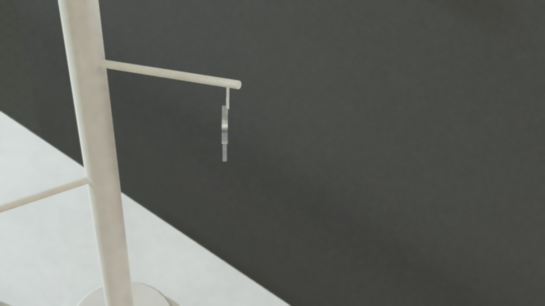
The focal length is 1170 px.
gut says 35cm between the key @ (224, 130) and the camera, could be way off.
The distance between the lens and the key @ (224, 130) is 76.4cm.
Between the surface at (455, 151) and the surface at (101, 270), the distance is 32.7cm.
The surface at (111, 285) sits 103cm from the camera.
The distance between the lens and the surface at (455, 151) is 102.8cm.
